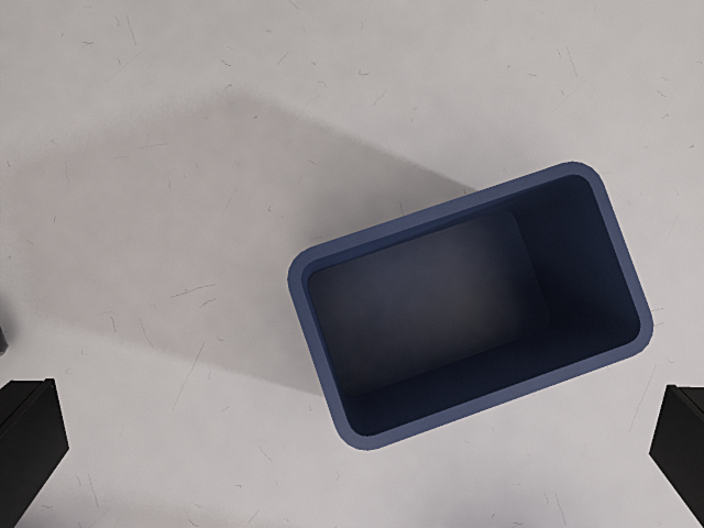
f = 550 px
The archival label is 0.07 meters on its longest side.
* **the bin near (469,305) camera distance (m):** 0.24
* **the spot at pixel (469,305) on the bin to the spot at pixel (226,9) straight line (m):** 0.17
